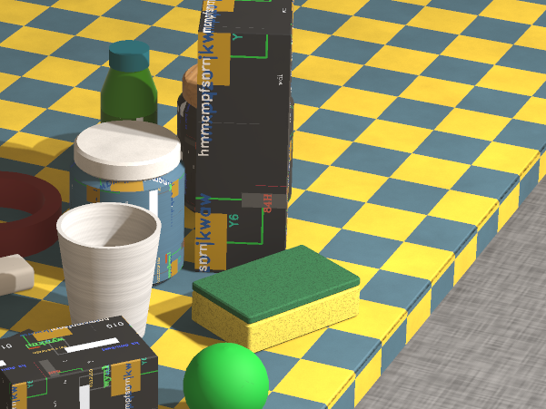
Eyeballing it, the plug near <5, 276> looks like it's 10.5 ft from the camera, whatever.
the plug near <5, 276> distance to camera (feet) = 6.5
